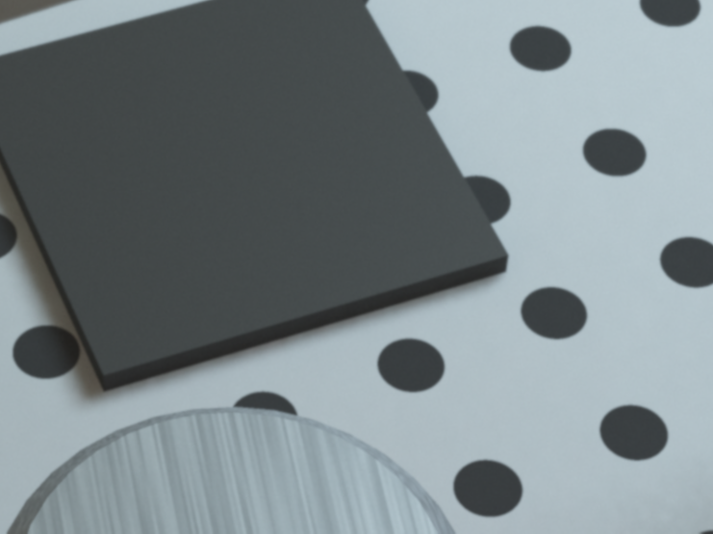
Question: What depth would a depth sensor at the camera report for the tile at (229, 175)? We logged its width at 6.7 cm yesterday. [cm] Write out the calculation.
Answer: Real size = 6.7 cm (your figure)
Endpoints: (30, 229), (426, 111)
Size in pixels = sqrt((426 - 30)**2 + (229 - 111)**2) = 413 px
Focal length ~ 3190 px
Distance from the camera = focal length * real size / size in pixels = 3190 * 6.7 / 413 = 51.8 cm
